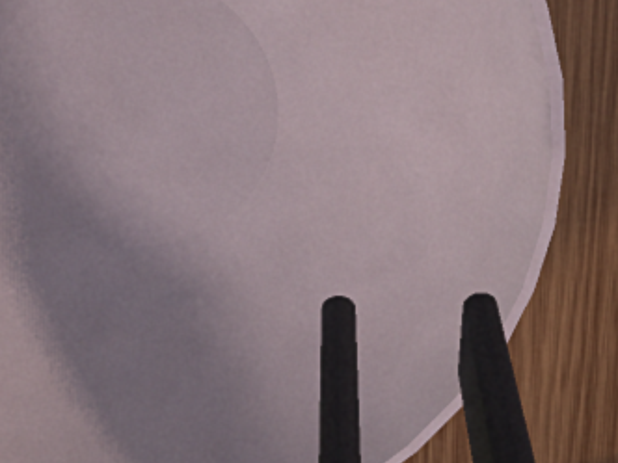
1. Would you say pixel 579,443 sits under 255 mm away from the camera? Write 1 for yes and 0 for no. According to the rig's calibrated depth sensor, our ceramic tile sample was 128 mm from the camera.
0.
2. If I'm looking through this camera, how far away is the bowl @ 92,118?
Approx. 240 mm.
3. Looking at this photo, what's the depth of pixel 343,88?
Approx. 239 mm.
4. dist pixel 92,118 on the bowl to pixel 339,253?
Approx. 78 mm.
